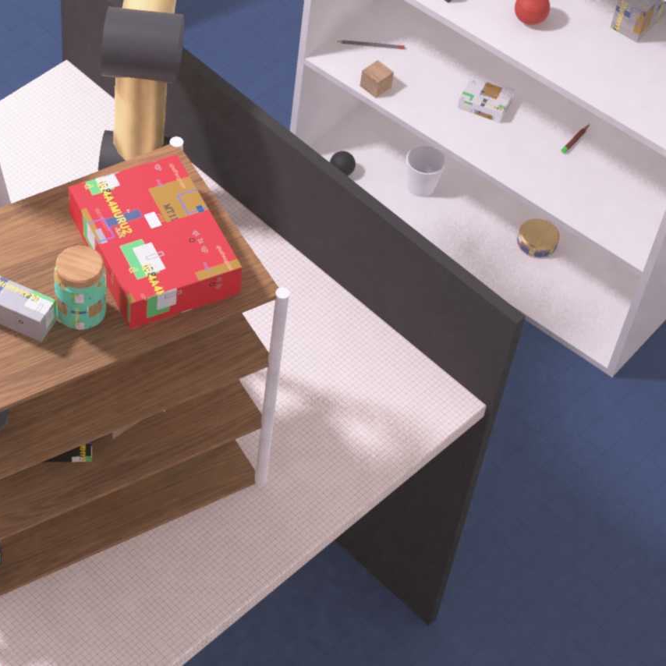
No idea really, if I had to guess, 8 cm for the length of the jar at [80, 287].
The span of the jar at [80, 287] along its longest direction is 11 cm.
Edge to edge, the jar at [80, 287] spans 6 cm.
